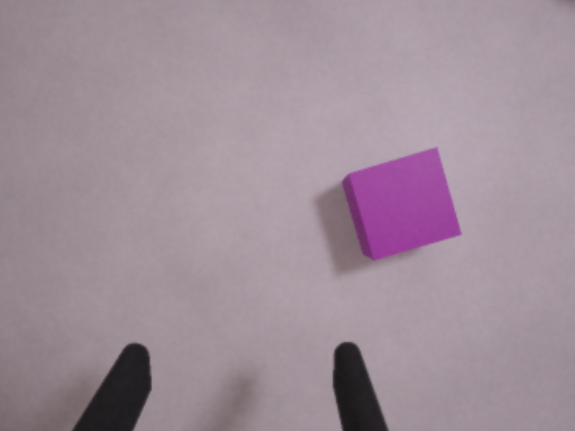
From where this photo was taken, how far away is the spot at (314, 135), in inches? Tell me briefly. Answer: Close to 10.1in.
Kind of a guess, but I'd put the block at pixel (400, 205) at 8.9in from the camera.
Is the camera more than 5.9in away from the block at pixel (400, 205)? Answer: Yes
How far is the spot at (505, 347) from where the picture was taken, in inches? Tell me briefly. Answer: I'd say 9.9in.
